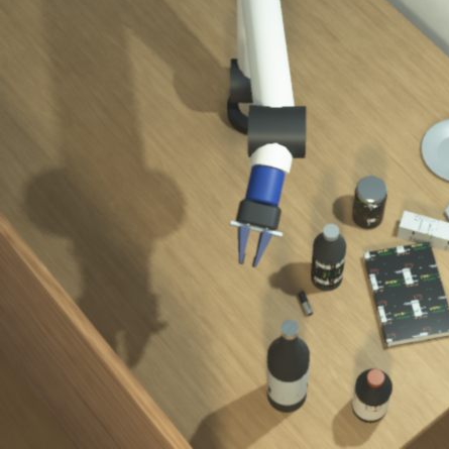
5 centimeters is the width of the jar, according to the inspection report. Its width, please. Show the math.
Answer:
Actual size = 5.0 cm (from the question)
Answer: 5.0 cm
